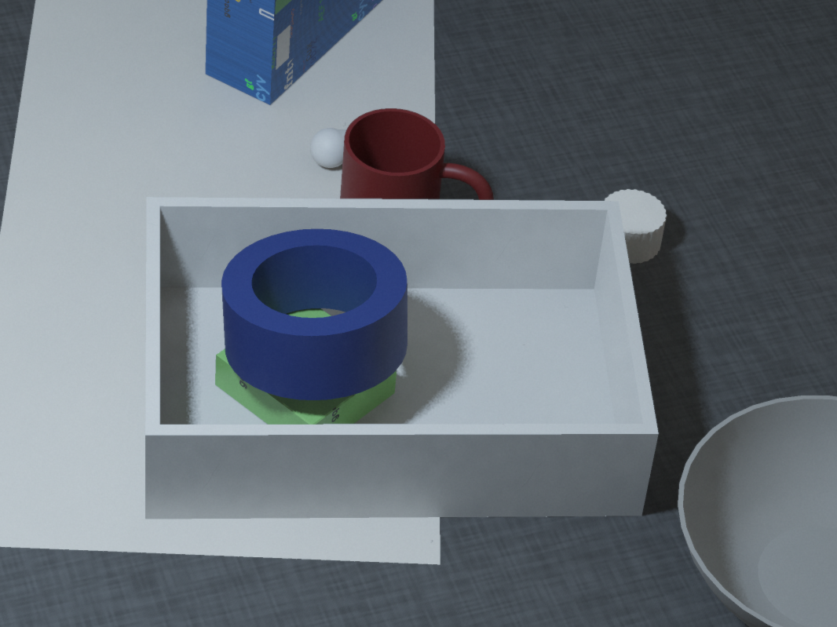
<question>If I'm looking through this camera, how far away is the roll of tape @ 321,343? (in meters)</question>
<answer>1.6 metres</answer>
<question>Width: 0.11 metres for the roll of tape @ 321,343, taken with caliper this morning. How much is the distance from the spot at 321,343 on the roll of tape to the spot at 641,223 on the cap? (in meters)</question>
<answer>0.29 metres</answer>
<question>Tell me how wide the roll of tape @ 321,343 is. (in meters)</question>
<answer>0.11 metres</answer>
